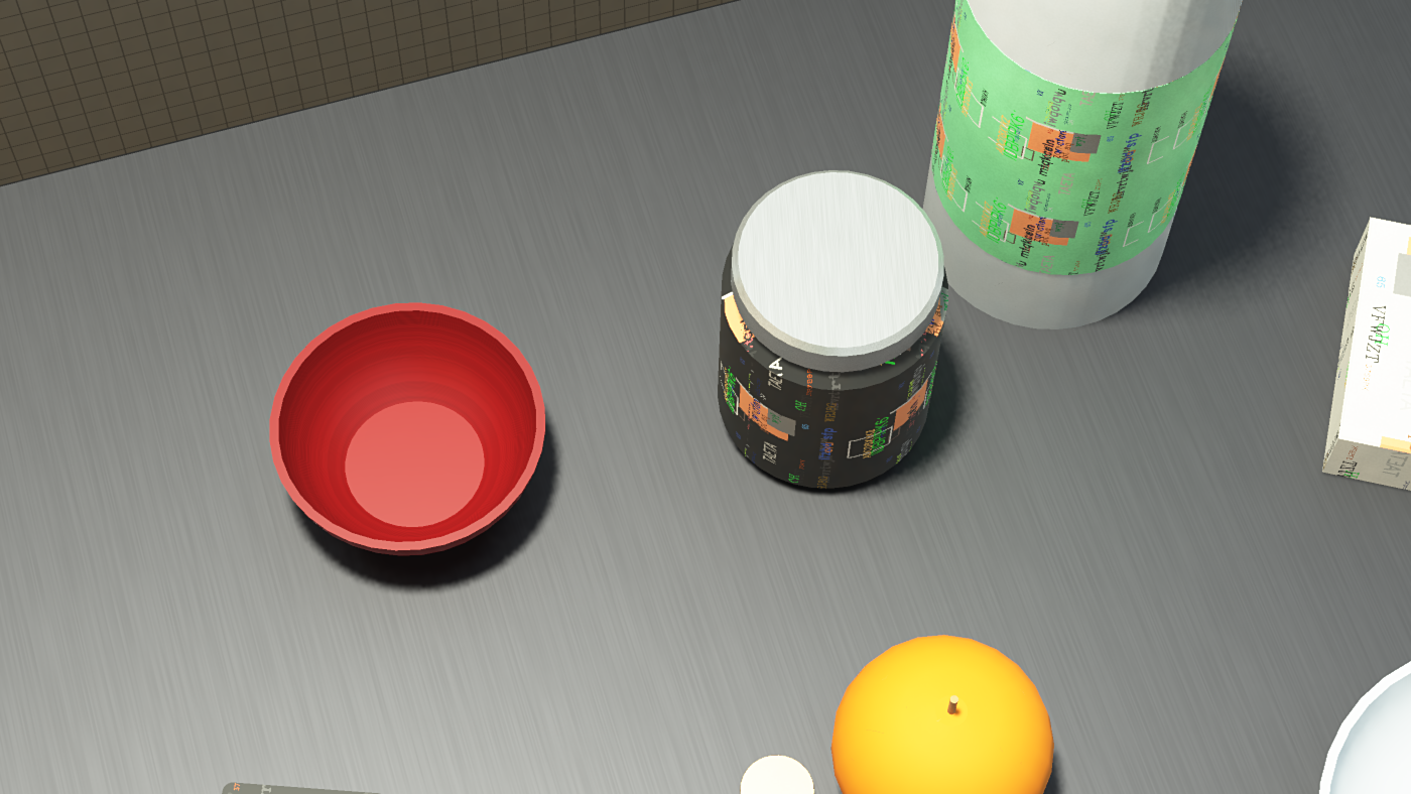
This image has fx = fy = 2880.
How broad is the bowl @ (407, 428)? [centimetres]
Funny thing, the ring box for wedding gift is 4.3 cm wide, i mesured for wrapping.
I'd say 9.2 centimeters.
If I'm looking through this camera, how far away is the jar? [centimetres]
The jar sits about 90.8 centimeters away.
